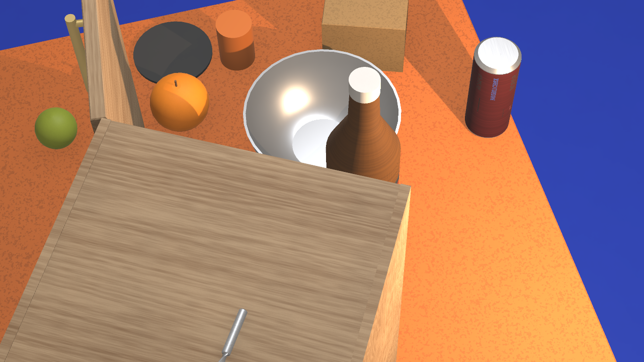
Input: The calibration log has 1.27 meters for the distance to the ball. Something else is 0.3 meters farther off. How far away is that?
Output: 1.57 meters.
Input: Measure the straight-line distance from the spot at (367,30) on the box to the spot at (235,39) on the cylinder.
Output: 0.14 meters.
